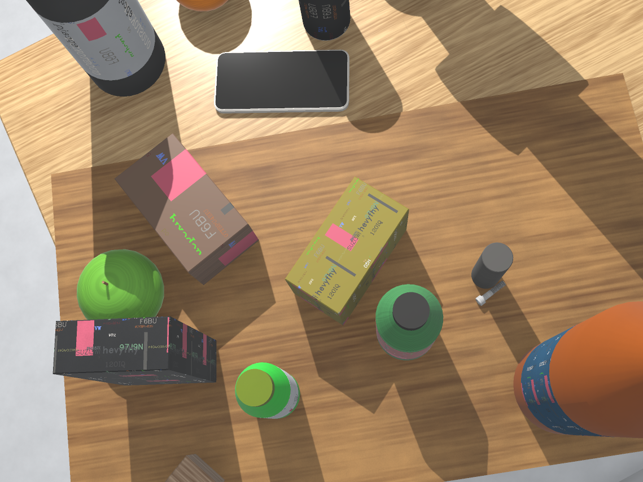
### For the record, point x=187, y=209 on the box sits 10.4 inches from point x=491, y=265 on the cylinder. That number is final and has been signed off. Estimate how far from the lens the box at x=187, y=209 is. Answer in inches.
~25.3 inches

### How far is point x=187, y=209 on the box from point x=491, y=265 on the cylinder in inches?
10.4 inches

